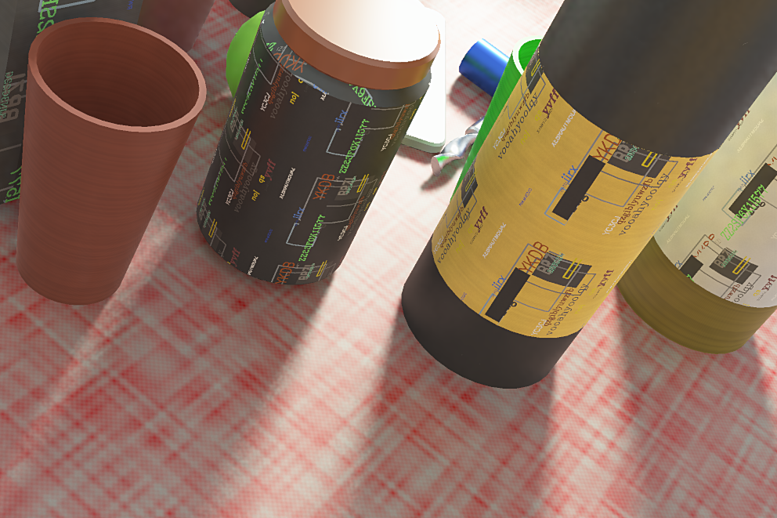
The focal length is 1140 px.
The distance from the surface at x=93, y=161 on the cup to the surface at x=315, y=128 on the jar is 10.2cm.
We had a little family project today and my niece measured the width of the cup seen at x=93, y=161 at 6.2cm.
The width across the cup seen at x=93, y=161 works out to 6.2cm.
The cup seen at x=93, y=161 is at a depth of 43.7cm.
